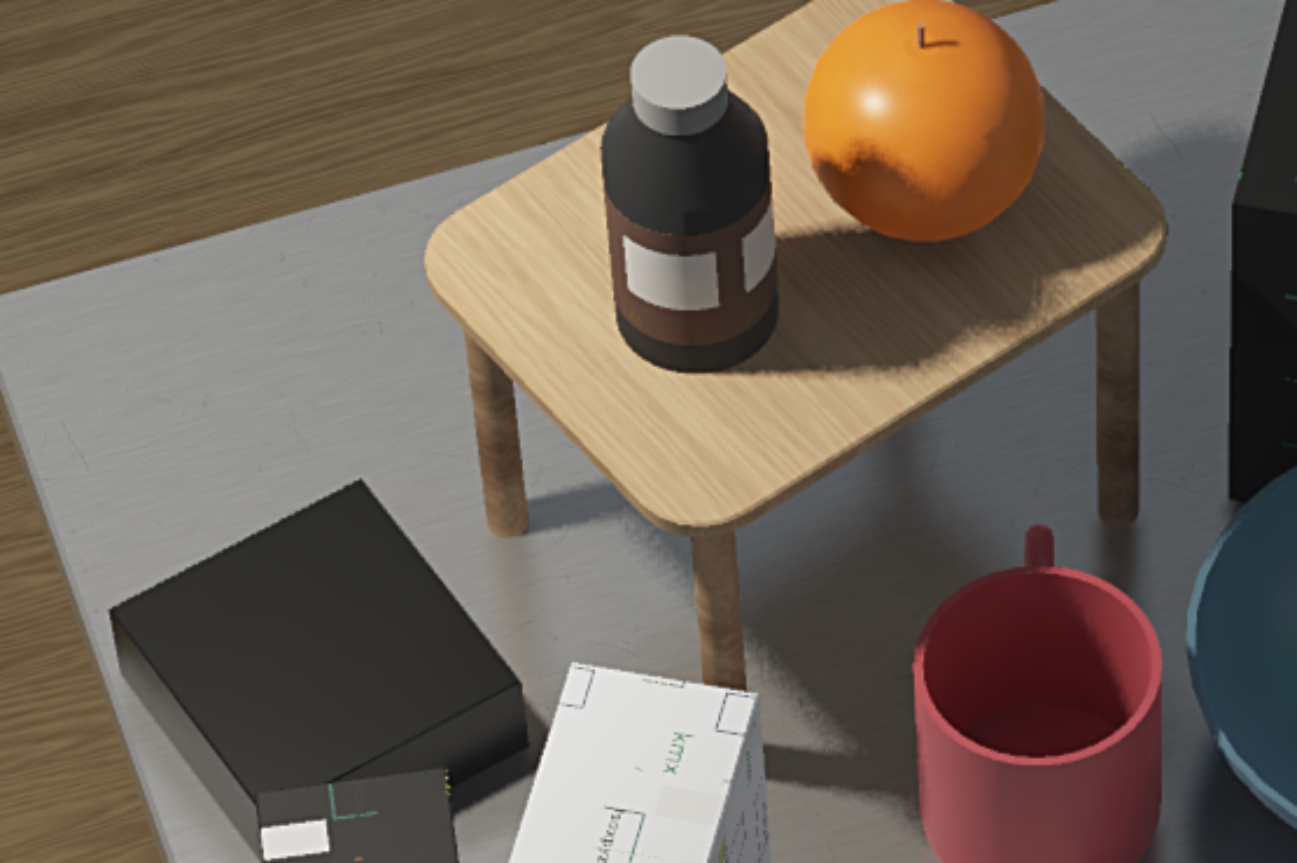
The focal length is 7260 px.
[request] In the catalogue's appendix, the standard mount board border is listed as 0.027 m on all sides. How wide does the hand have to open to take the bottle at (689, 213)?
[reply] 0.05 m.
